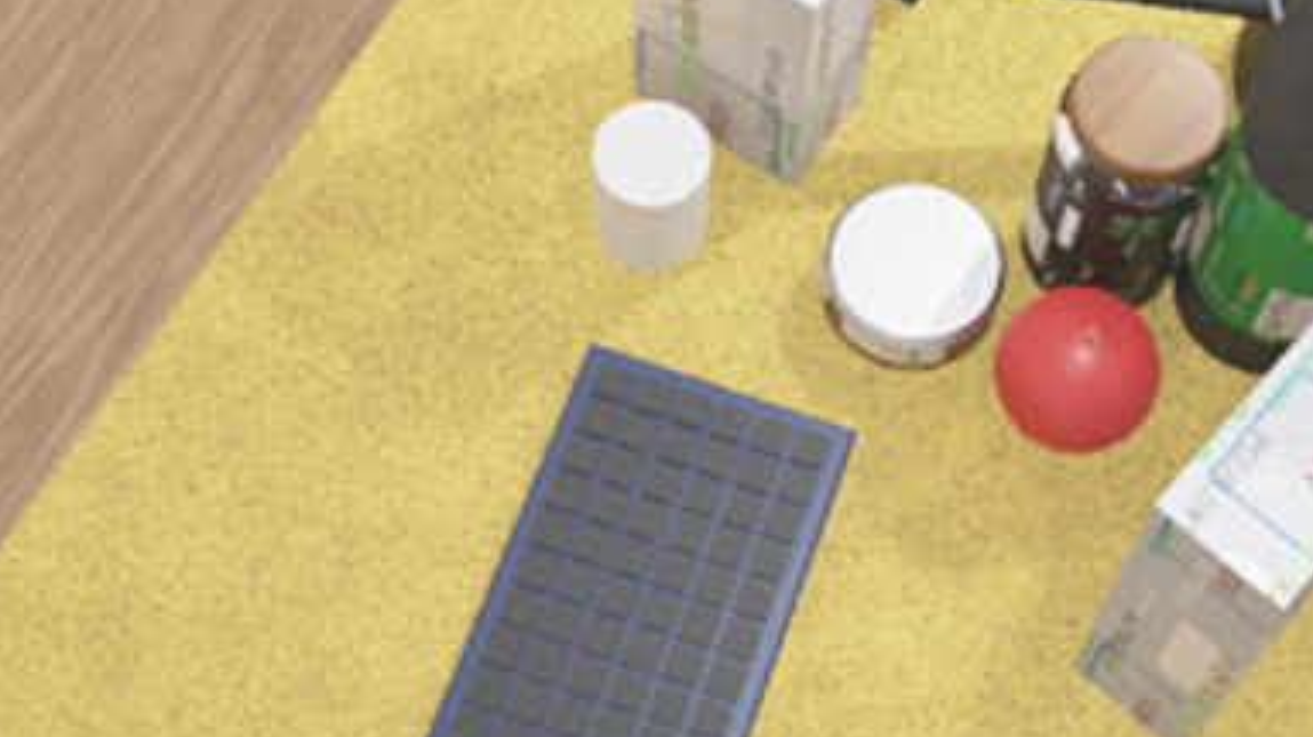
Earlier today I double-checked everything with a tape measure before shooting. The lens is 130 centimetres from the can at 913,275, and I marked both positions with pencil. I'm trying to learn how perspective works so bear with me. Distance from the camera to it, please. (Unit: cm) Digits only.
130
